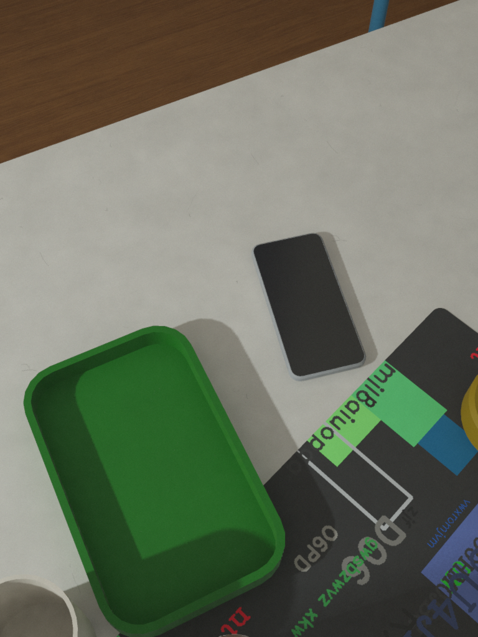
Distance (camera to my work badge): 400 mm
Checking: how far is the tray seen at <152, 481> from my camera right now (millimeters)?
682 mm.
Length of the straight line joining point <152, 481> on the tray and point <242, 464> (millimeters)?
77 mm.
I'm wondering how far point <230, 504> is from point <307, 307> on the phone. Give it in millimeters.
198 mm.
